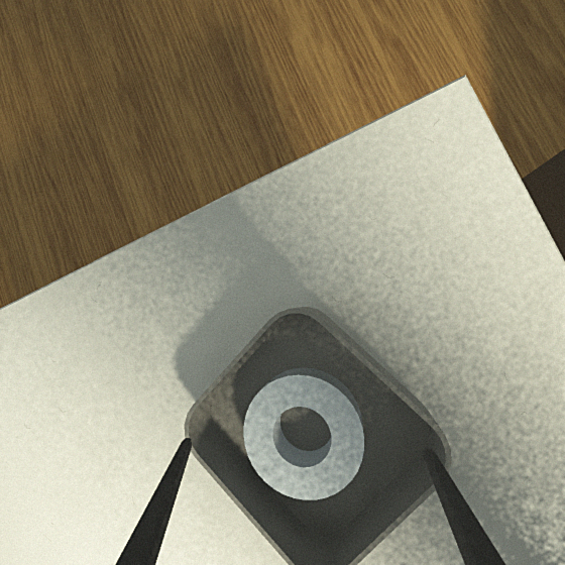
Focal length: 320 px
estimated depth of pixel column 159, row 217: 1.045 m
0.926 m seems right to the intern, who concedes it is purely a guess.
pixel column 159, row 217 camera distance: 1.045 m
